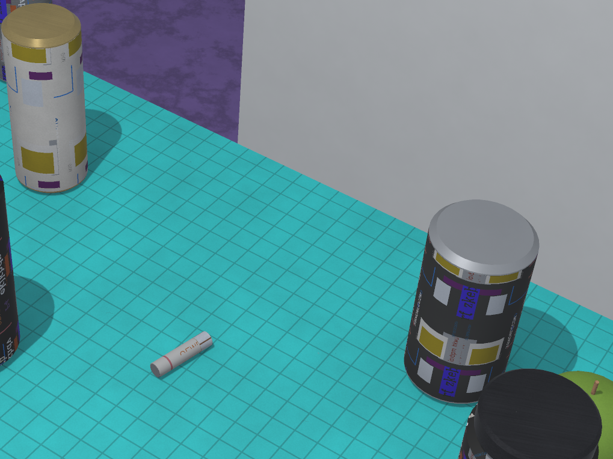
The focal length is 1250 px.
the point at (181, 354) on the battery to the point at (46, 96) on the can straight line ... 20.6 centimetres
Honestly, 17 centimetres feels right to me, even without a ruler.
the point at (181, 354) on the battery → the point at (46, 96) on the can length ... 20.6 centimetres
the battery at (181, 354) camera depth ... 79.7 centimetres
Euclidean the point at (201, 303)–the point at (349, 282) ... 10.6 centimetres
